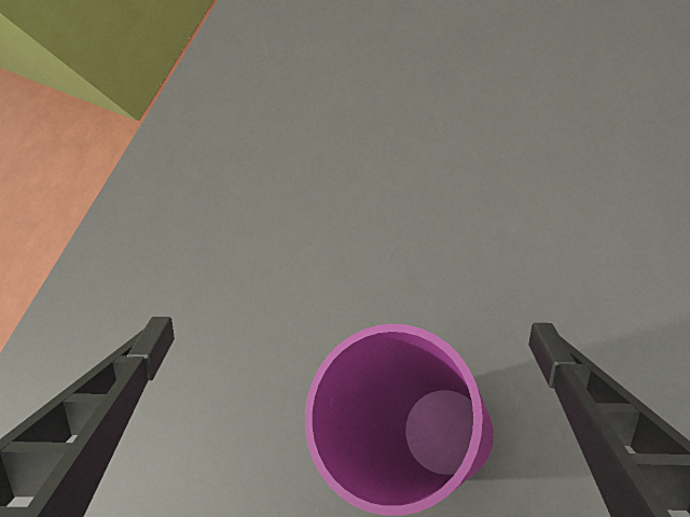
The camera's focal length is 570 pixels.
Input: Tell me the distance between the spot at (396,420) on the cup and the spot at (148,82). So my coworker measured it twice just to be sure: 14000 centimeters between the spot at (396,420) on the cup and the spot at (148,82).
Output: 14000 centimeters can't be right. It looks like about 139.6 centimeters.
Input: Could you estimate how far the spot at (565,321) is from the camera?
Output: approximately 28.4 centimeters
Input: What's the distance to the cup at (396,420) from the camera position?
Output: approximately 28.2 centimeters
